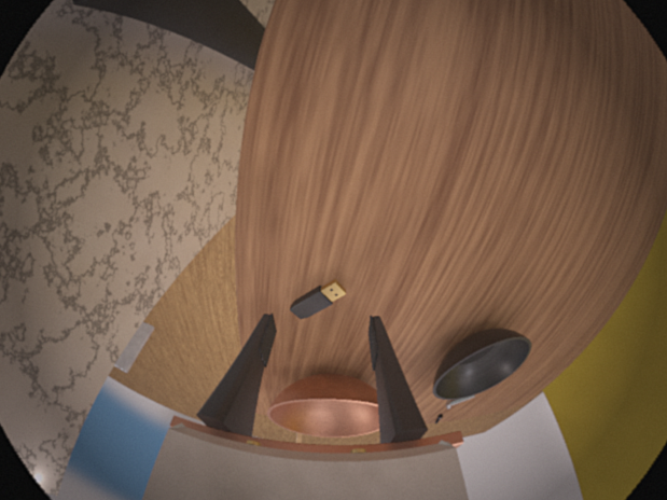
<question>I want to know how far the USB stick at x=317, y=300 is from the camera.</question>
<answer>Maybe 155 millimetres.</answer>
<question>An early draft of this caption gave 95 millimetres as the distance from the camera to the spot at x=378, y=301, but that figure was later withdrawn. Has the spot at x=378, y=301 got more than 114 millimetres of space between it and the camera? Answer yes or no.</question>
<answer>Yes.</answer>
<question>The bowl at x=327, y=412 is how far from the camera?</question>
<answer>That's 240 millimetres.</answer>
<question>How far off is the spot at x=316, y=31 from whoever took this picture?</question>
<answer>The camera is 82 millimetres from the spot at x=316, y=31.</answer>
